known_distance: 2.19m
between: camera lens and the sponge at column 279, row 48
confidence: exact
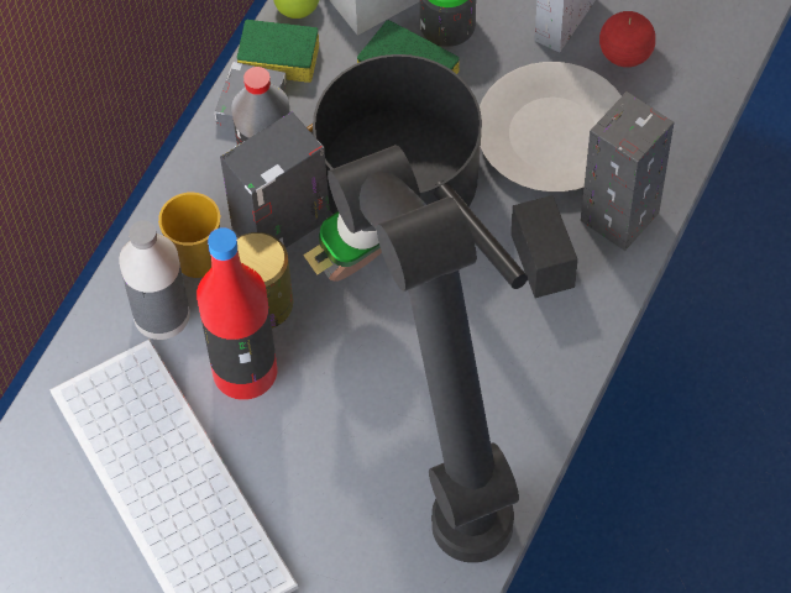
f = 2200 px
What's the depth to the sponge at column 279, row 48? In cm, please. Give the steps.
Depth ≈ 219.0 cm (given)
There's nothing to calculate: the depth is 219.0 cm.
